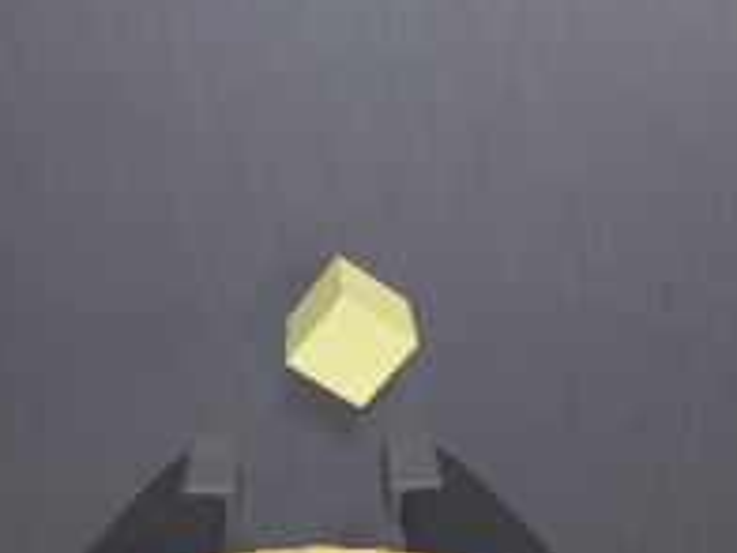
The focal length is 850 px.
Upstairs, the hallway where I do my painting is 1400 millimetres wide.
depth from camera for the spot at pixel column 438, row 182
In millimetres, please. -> 186
